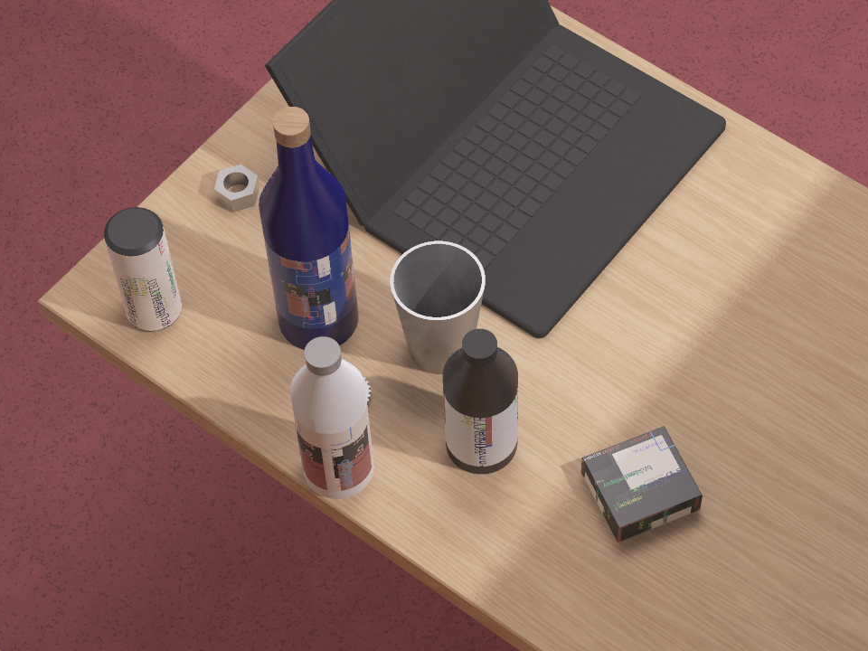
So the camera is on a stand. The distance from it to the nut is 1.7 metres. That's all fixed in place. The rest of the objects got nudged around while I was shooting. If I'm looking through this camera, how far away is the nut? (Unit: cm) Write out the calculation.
Depth ~ 170.0 cm, as given
No estimate is needed, so the answer is 170.0 cm.
